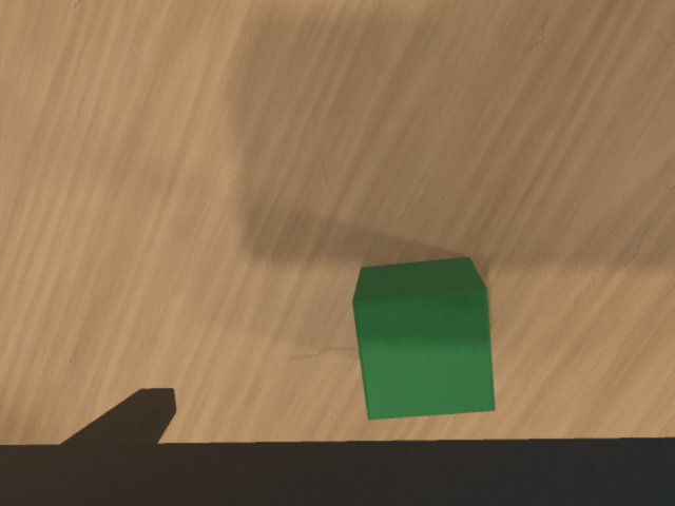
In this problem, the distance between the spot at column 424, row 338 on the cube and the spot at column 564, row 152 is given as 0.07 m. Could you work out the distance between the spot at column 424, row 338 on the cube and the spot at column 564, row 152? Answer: 0.07 m
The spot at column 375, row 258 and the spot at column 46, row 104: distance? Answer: ~0.111 m
